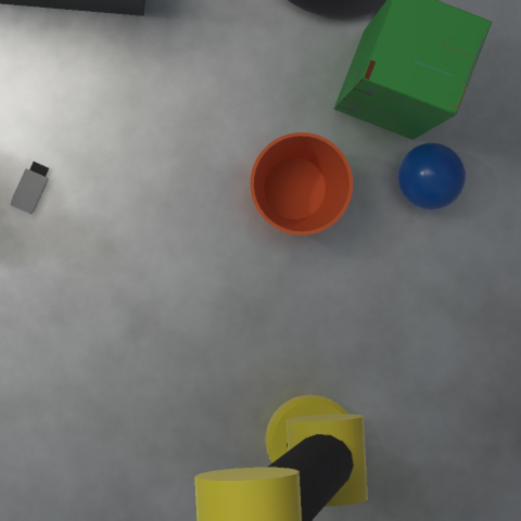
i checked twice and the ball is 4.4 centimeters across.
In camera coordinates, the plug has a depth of 110.6 centimeters.
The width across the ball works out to 4.4 centimeters.
